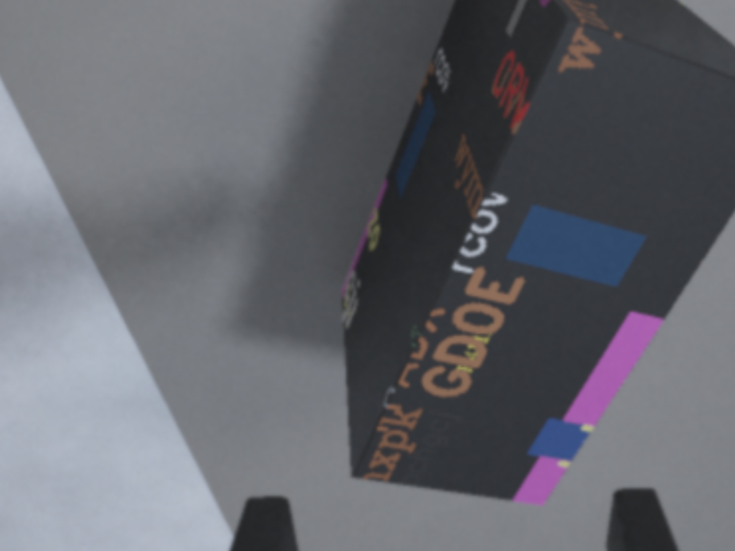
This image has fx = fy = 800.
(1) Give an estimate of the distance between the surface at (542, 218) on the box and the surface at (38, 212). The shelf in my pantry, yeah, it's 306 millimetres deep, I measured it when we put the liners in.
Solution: approximately 182 millimetres
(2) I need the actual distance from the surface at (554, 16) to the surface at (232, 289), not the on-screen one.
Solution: approximately 179 millimetres
